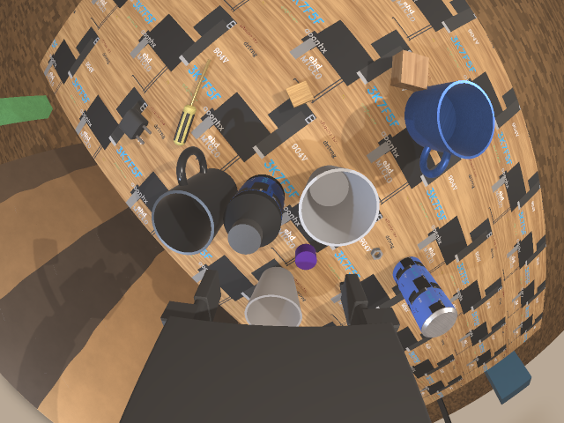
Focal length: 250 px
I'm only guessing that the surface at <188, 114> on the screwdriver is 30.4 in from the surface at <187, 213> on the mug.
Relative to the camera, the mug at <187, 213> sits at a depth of 12.5 in.
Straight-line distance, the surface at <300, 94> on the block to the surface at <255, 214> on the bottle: 6.2 in.
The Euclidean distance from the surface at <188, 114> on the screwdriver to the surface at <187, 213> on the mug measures 5.1 in.
